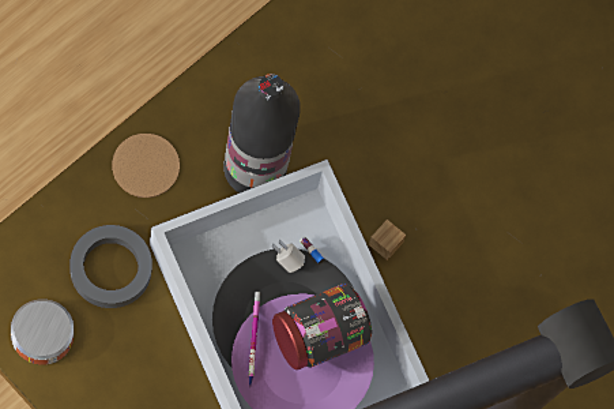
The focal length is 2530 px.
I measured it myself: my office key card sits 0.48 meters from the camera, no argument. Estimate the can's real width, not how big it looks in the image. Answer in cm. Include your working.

Depth ≈ 341.2 cm
Edges: (11, 331), (72, 331)
Size in pixels = 72 - 11 = 61 px
True size = depth × size in pixels / focal length = 341.2 × 61 / 2530 = 8.2 cm
